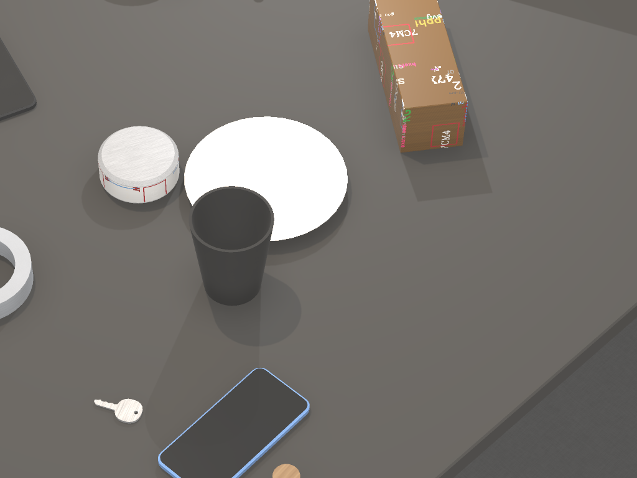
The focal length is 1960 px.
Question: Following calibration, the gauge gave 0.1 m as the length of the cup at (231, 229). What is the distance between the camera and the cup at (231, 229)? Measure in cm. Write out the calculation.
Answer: Physical size ≈ 10.0 cm (as stated)
Endpoints: (215, 301), (237, 186)
Size in pixels = √((237 - 215)² + (301 - 186)²) = 117 px
Depth = focal length × physical size / size in pixels = 1960 × 10.0 / 117 = 167.5 cm
